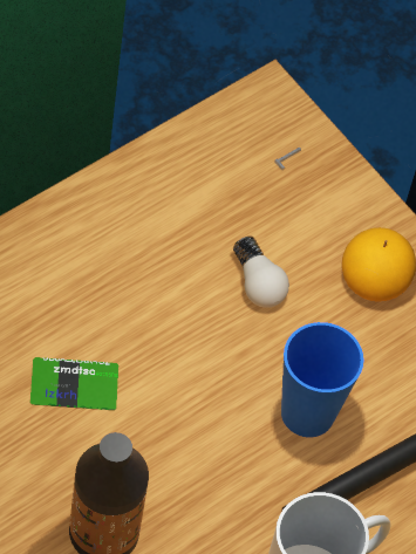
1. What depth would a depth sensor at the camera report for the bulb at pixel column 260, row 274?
2.47m
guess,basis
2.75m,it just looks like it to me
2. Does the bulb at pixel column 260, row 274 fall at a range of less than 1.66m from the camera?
no
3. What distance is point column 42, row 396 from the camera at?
2.42m
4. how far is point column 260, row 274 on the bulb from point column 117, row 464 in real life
0.35m
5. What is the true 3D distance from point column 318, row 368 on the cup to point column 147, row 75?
1.06m
